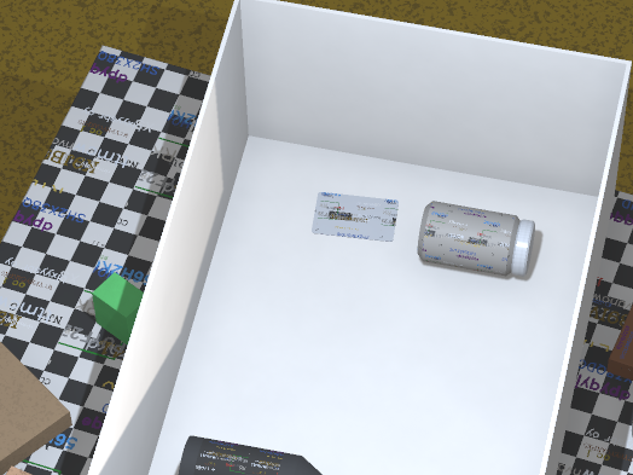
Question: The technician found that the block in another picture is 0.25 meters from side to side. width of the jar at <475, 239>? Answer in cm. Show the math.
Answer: Depth ≈ 272.4 cm
Edges: (470, 268), (481, 209)
Apparent size = √((481 − 470)² + (268 − 209)²) = 60 px
Focal length ≈ 2660 px
Real size = depth × apparent size / focal length = 272.4 × 60 / 2660 = 6.1 cm
